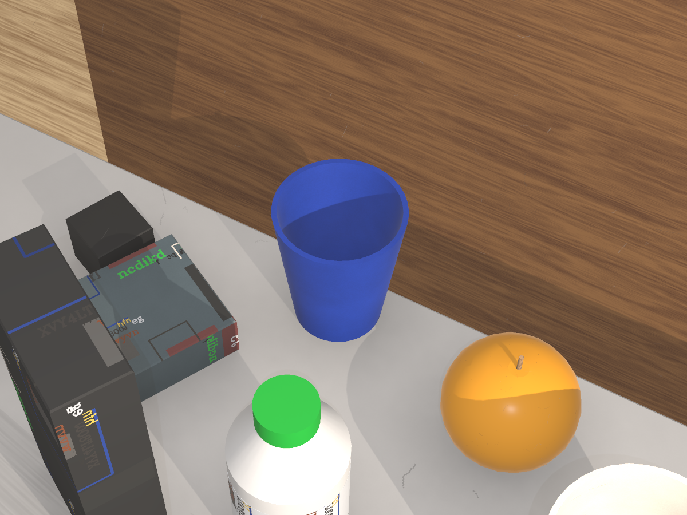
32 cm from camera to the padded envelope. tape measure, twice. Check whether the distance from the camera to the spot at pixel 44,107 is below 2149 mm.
yes
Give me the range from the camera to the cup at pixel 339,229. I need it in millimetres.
704
